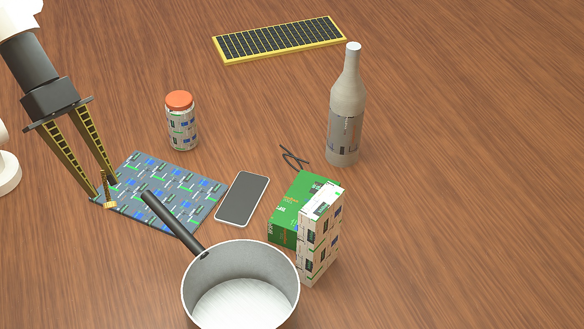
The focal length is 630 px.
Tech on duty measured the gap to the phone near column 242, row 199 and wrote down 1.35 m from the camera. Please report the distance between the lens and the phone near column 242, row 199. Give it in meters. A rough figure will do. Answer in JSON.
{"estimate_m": 1.35}

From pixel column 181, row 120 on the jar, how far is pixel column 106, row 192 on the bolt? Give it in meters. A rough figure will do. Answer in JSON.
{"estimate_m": 0.5}

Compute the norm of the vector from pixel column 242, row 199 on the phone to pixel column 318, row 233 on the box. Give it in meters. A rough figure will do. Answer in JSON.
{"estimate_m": 0.29}

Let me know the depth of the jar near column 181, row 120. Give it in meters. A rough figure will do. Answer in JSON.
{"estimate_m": 1.39}

